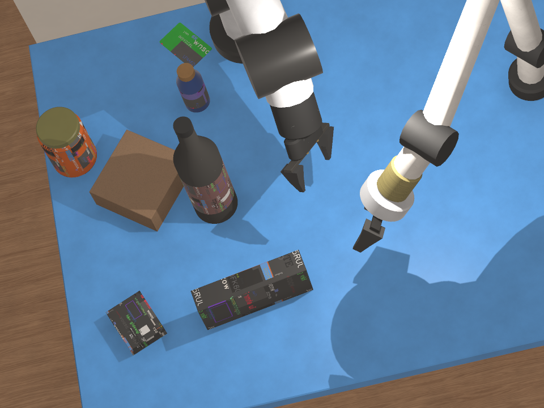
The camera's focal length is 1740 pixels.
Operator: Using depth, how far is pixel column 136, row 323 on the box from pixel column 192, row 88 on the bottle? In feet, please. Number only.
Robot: 1.4
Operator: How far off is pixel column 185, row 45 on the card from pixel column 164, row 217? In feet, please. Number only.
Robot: 1.1
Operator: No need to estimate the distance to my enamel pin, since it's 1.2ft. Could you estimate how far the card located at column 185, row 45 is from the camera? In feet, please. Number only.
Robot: 10.3
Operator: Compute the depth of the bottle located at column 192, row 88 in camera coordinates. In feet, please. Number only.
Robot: 9.8
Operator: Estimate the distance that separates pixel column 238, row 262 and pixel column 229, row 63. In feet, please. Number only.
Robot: 1.3
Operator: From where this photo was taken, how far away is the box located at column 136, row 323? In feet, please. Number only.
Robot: 9.5
